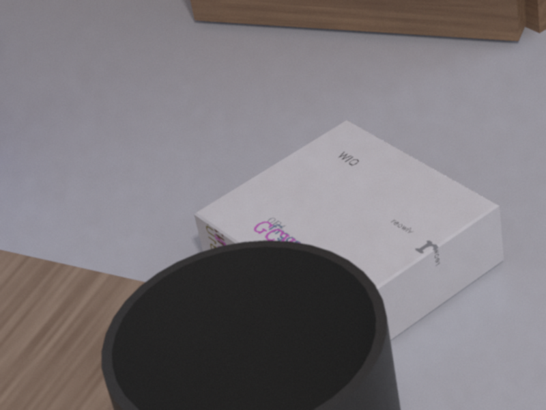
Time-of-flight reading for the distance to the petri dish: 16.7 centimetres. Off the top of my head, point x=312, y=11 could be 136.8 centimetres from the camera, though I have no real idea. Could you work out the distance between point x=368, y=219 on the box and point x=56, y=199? ~15.2 centimetres
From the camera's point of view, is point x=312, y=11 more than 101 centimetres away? no
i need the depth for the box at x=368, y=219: ~54.3 centimetres
